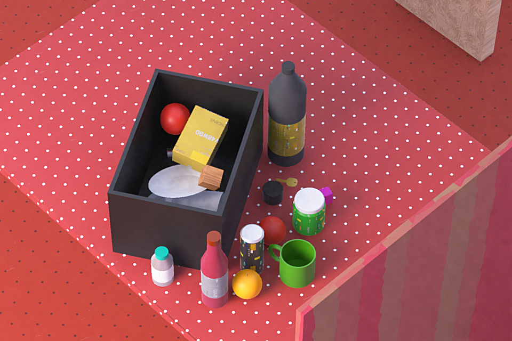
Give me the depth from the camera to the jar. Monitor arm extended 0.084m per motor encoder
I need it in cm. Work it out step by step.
Real span: about 7.3 cm
Edge pixels: (292, 210), (324, 212)
Span in the image = sqrt((324 - 292)^2 + (212 - 210)^2) = 32 px
Focal length: about 1810 px
Depth = focal length * real span / span in the image = 1810 * 7.3 / 32 = 412.9 cm
